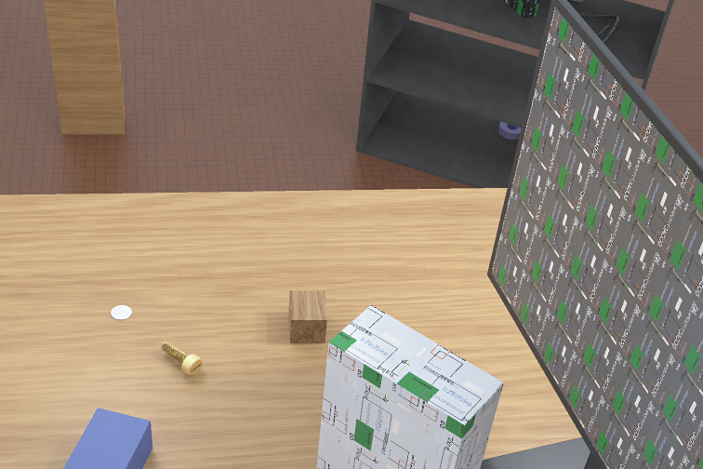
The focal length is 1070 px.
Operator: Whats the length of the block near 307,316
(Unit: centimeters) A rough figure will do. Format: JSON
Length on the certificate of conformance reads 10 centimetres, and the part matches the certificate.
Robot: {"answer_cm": 10}
